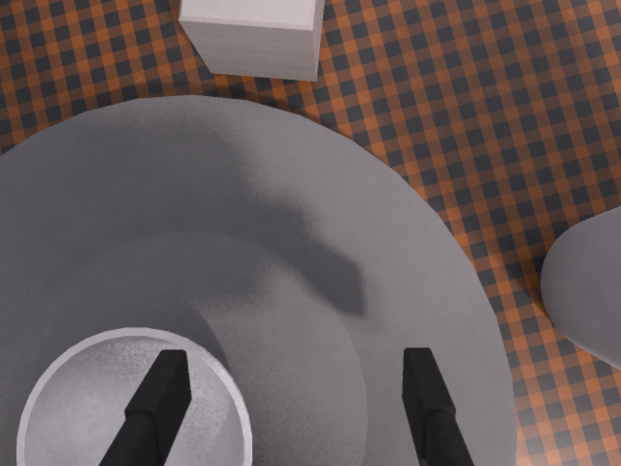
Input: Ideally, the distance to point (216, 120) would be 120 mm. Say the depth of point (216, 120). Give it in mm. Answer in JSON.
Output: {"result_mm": 193}
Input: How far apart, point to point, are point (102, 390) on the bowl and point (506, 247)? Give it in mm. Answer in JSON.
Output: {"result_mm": 179}
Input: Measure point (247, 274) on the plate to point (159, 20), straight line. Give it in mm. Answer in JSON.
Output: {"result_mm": 122}
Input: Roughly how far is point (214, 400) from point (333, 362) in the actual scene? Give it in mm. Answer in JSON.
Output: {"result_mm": 51}
